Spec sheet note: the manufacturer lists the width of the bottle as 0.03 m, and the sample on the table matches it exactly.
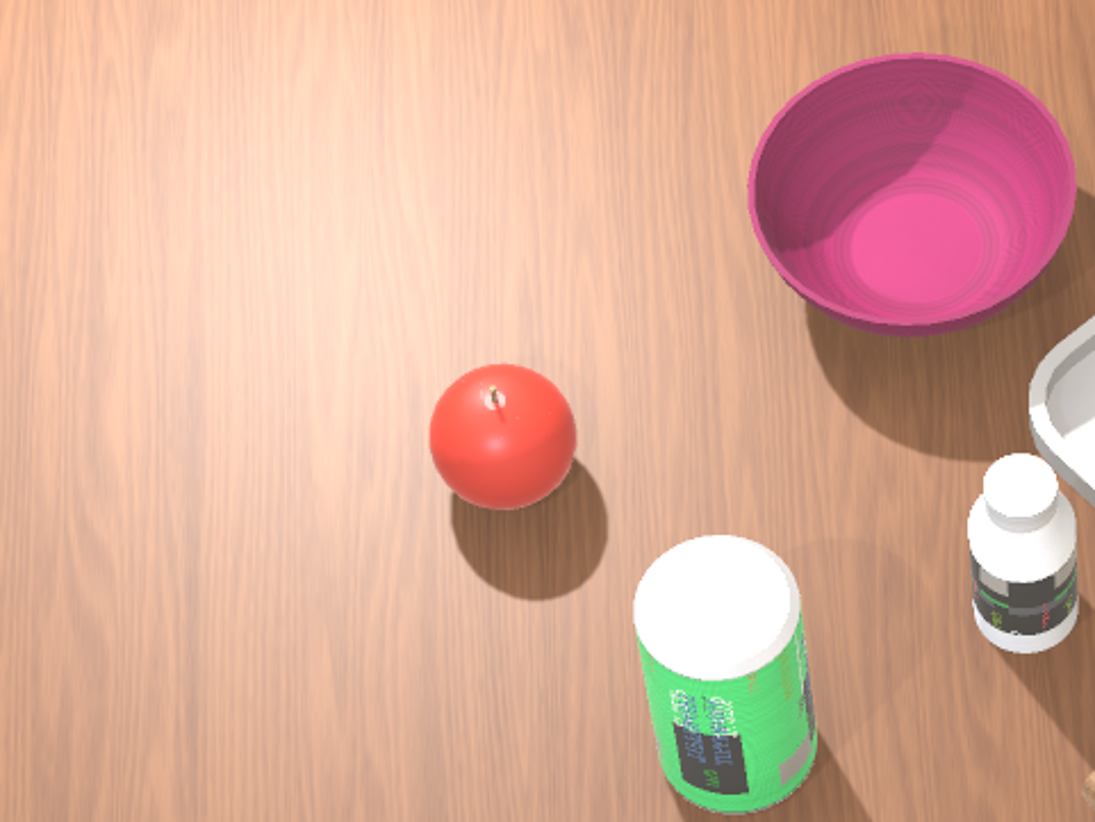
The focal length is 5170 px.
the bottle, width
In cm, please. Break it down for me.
Real size = 3.0 cm (your figure)
No estimate is needed, so the answer is 3.0 cm.
